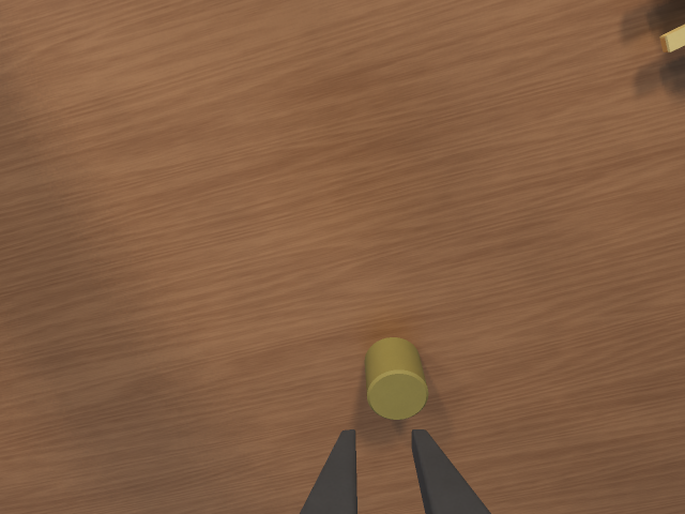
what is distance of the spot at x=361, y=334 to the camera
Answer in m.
0.241 m
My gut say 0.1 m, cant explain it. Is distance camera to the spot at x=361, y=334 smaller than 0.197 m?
nope
